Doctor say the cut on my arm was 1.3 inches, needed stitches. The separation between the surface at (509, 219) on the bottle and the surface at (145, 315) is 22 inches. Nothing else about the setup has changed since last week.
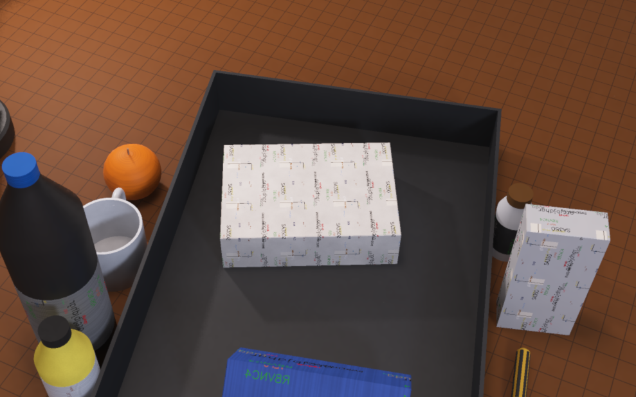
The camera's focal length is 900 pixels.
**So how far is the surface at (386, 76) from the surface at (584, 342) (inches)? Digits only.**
25

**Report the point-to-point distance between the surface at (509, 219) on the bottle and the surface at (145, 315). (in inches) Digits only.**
22

